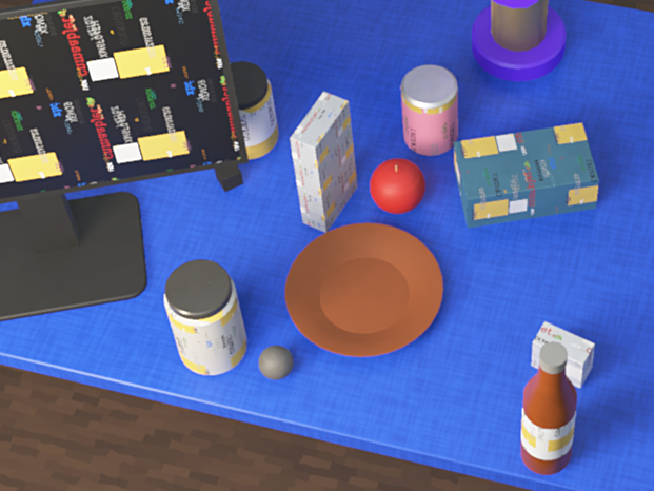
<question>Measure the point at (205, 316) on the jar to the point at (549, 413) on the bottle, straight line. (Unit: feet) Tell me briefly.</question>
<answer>Somewhere around 1.4 feet.</answer>
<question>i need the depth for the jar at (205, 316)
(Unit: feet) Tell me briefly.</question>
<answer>Roughly 6.1 feet from the viewpoint.</answer>
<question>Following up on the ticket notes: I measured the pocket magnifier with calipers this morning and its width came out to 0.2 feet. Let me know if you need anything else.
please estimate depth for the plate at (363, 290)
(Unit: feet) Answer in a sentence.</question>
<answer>The depth is 6.6 feet.</answer>
